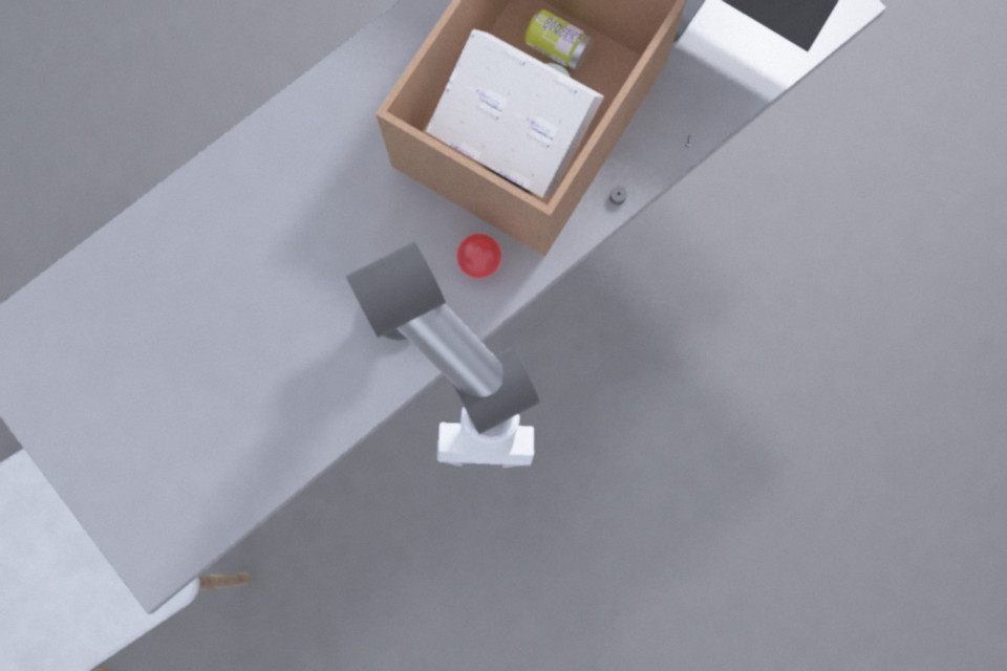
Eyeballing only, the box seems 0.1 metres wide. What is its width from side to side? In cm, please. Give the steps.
Distance ≈ 159.7 cm
Edges: (449, 79), (576, 148)
Size in pixels = √((576 - 449)² + (148 - 79)²) = 145 px
Focal length ≈ 1070 px
Real size = distance × size in pixels / focal length = 159.7 × 145 / 1070 = 21.6 cm
